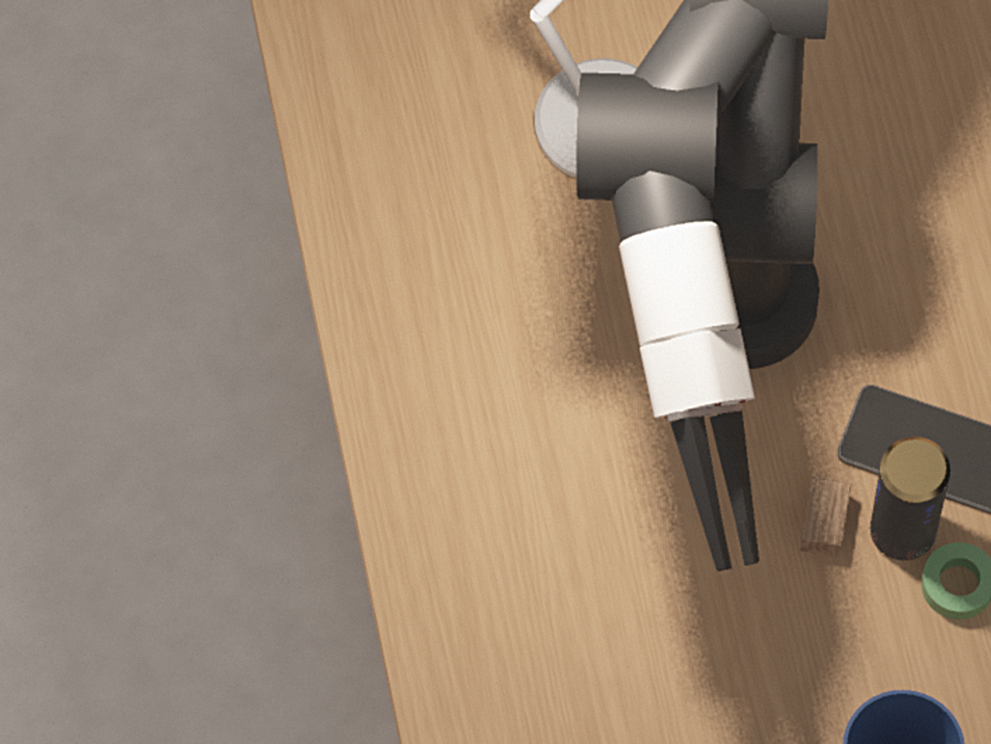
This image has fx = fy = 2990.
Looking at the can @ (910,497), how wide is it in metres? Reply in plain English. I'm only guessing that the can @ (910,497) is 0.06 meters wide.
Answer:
Edge to edge, the can @ (910,497) spans 0.05 meters.
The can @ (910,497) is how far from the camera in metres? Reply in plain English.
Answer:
The camera is separated from the can @ (910,497) by 2.24 meters.
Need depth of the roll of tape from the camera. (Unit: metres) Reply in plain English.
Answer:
The range from the camera to the roll of tape is 2.35 meters.
